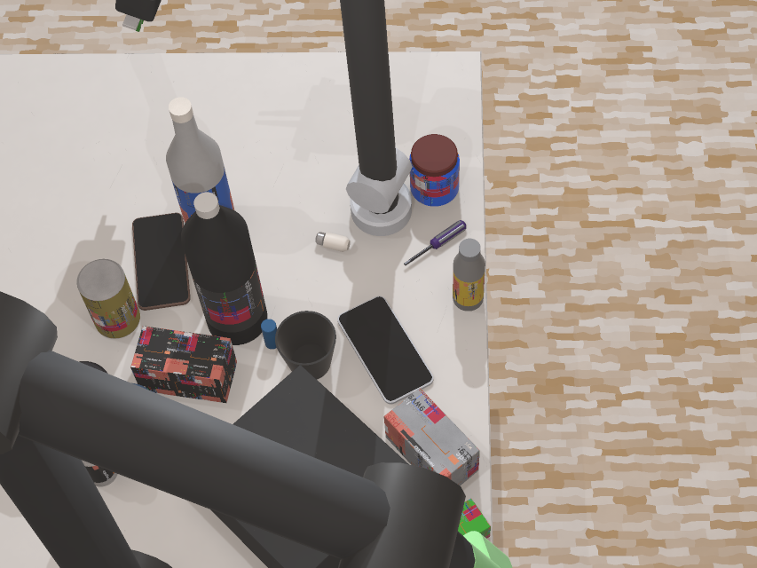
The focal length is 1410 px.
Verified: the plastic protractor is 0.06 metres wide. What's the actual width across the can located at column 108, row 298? 0.06 metres
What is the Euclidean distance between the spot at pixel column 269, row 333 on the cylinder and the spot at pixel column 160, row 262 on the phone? 0.23 metres
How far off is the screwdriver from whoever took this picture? 2.09 metres
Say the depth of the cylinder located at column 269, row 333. 1.97 metres
